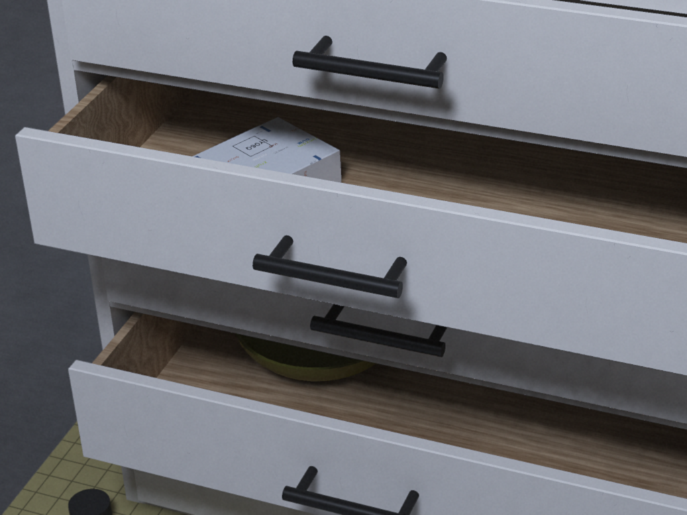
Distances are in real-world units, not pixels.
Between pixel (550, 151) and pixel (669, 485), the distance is 27.3 cm.
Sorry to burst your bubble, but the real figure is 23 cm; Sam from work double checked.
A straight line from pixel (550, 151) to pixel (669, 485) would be 23 cm long.
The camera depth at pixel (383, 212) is 87 cm.
